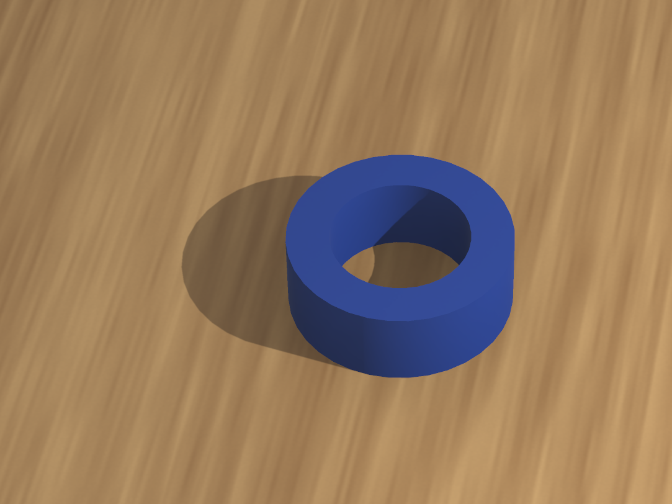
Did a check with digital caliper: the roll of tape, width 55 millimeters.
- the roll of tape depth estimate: 707 millimeters
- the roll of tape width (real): 55 millimeters
